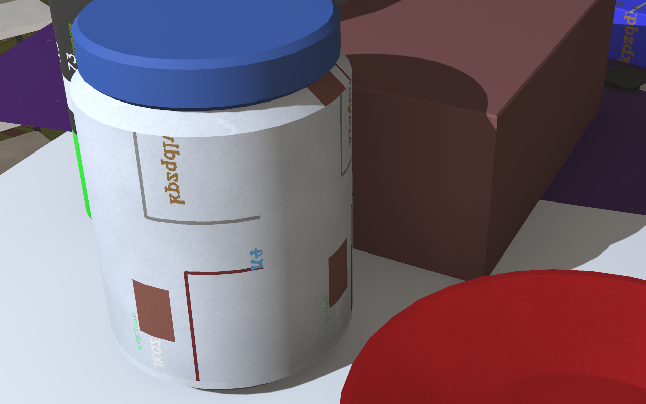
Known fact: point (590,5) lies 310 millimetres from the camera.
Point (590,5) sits 310 millimetres from the camera.
